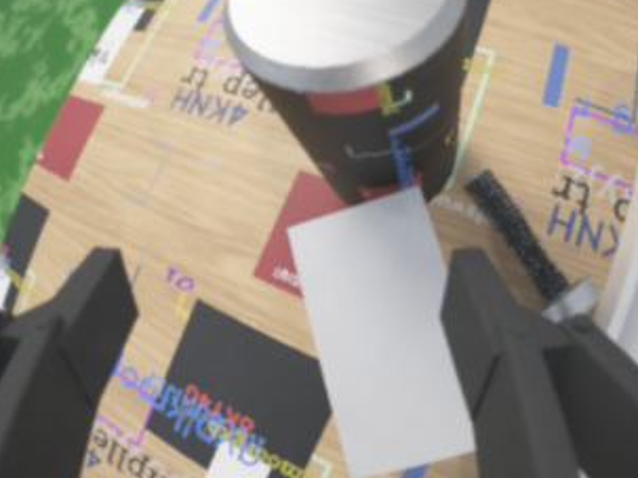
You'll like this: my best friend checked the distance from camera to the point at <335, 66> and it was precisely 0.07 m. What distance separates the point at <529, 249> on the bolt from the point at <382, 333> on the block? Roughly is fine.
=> 0.06 m
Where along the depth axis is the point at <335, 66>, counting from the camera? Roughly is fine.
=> The answer is 0.07 m.
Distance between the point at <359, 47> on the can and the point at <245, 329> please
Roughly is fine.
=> I get 0.12 m.
